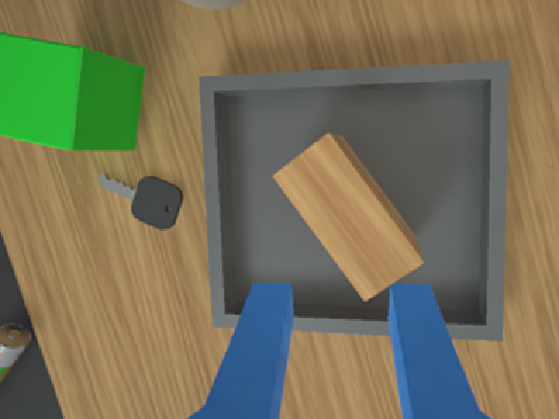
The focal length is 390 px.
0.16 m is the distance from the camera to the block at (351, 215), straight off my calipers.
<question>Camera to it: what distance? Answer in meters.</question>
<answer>0.16 m</answer>
